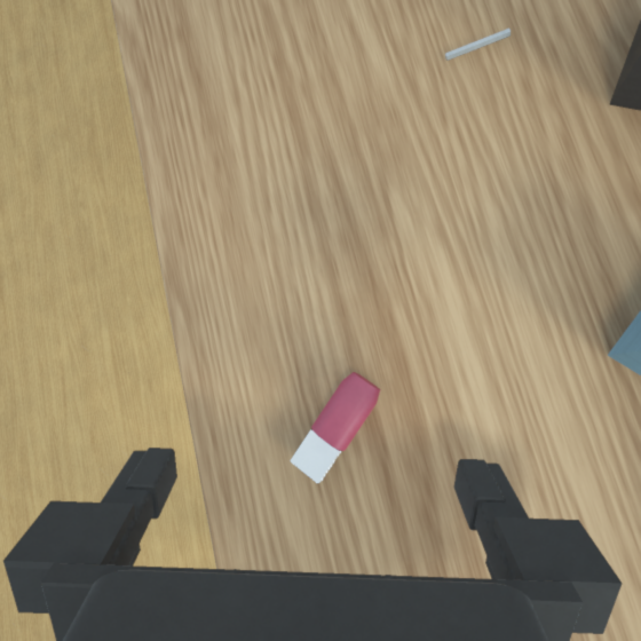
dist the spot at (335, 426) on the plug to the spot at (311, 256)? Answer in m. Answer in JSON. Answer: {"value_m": 0.084}
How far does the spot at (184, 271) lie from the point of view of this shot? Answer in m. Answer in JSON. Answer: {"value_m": 0.24}
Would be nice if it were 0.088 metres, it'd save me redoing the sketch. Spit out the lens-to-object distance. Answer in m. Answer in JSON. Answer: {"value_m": 0.24}
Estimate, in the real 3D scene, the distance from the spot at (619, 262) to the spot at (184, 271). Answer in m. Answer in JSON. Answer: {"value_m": 0.207}
